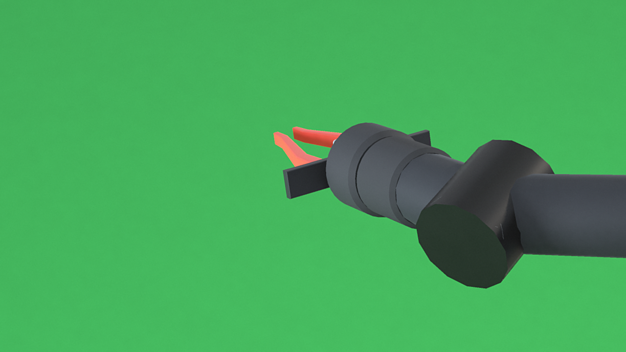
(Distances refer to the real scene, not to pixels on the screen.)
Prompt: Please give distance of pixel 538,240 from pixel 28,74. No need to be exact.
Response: 99 in

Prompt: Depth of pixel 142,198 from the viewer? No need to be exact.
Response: 113 in

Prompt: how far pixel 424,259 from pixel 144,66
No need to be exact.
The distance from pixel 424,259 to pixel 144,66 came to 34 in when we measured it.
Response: 34 in

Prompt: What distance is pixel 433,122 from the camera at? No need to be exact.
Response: 119 in

